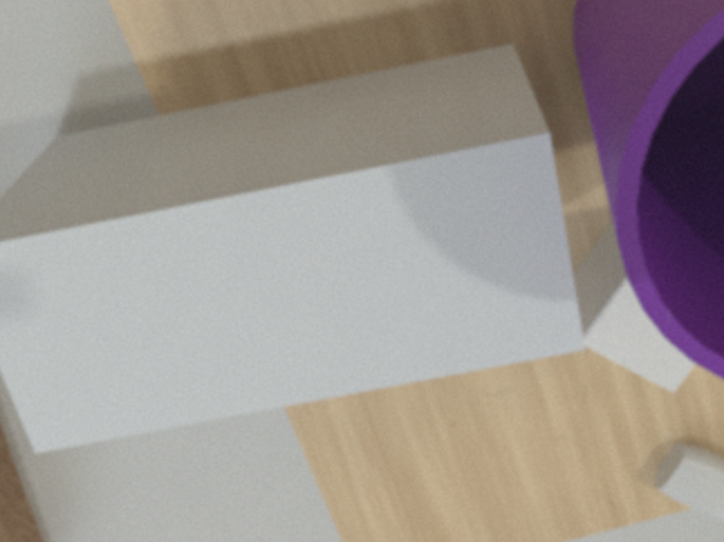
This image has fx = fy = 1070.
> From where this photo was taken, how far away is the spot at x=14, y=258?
around 8 inches
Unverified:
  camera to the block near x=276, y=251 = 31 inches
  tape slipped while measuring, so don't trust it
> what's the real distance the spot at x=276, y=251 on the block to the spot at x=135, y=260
around 1 inch
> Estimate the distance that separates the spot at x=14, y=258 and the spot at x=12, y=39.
around 3 inches
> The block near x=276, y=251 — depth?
around 8 inches
